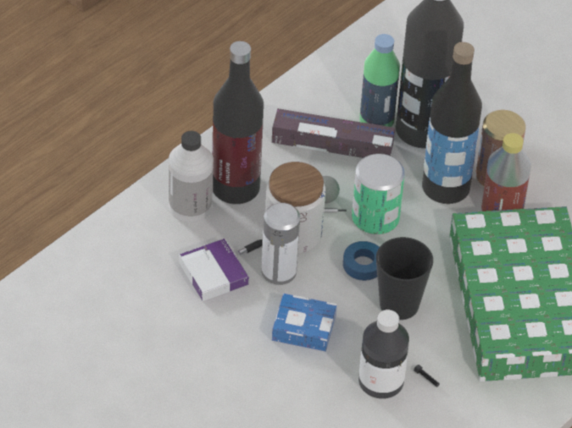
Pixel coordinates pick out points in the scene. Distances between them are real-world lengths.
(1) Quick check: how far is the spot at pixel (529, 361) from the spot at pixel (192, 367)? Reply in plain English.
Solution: In the real scene, the spot at pixel (529, 361) and the spot at pixel (192, 367) are separated by 0.49m, point to point.
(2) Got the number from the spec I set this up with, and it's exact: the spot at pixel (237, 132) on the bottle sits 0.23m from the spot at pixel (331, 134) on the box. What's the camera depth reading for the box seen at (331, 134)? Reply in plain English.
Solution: Seen from the camera, the box seen at (331, 134) lies at a depth of 3.81m.
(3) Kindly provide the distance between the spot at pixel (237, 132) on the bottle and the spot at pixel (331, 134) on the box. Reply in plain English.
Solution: The spot at pixel (237, 132) on the bottle and the spot at pixel (331, 134) on the box are 0.23m apart.
